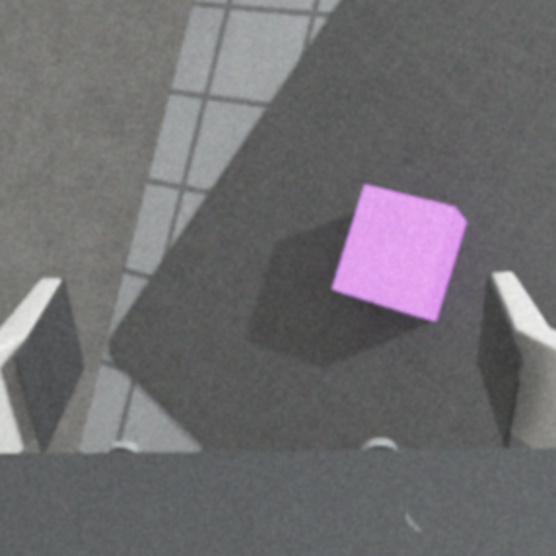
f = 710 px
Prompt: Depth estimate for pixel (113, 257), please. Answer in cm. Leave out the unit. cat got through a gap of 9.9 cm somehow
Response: 133.3

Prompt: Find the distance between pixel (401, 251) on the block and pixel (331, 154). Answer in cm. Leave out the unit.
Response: 7.6

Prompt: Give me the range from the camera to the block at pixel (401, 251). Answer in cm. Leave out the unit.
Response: 29

